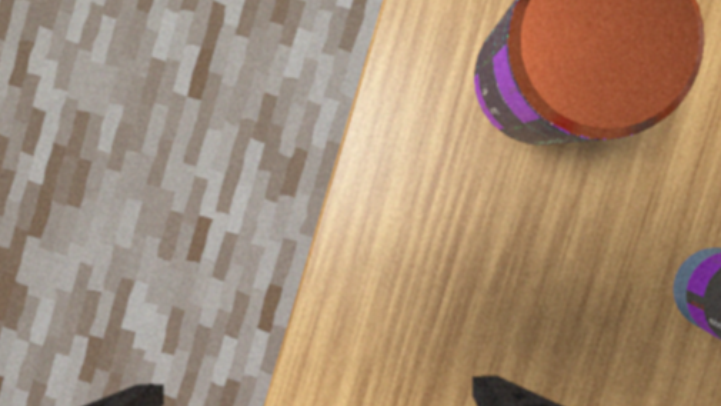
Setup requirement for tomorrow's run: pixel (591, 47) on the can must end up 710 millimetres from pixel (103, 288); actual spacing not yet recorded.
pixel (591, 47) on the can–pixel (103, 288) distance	1309 millimetres
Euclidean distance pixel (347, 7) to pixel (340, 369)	1043 millimetres
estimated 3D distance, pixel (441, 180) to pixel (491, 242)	44 millimetres
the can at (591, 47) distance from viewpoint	218 millimetres
